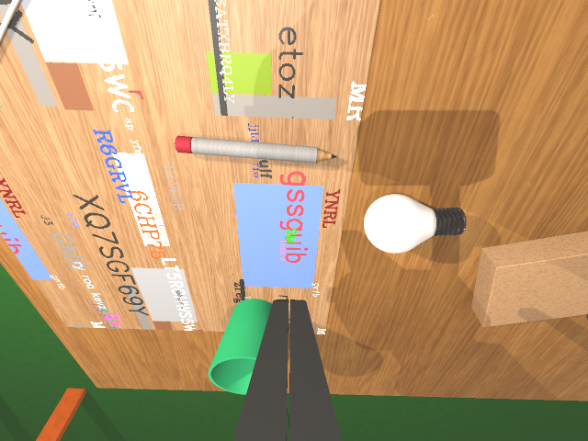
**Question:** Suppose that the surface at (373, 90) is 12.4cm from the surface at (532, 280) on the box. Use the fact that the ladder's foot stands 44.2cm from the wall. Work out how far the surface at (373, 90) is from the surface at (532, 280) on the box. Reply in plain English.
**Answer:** Straight line: 12.4cm.

